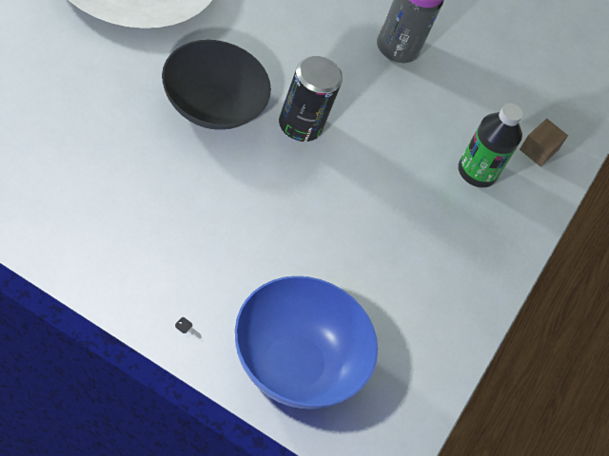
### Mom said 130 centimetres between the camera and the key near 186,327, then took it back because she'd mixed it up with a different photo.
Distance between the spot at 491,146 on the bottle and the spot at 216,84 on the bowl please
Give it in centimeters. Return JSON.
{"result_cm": 41}

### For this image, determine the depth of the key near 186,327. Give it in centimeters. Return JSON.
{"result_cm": 168}

